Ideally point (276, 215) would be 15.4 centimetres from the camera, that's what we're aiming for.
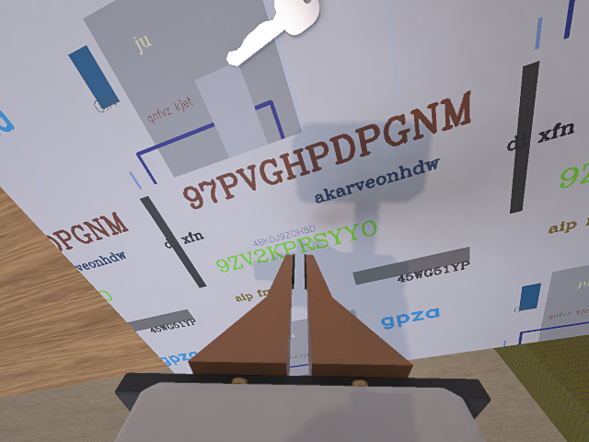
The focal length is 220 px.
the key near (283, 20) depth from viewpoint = 10.4 centimetres
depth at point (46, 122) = 13.4 centimetres
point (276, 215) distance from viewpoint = 15.3 centimetres
